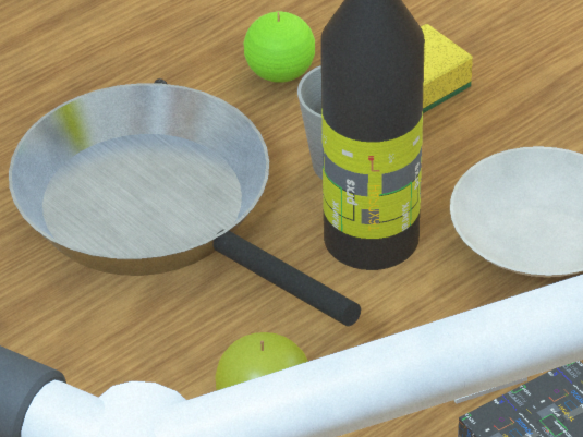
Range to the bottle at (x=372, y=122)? 1.86 metres
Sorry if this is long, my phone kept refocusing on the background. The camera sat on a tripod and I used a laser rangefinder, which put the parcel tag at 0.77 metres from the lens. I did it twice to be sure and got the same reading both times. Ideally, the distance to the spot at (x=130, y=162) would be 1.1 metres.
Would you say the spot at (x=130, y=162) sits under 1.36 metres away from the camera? no
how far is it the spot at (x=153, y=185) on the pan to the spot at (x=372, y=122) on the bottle 0.29 metres
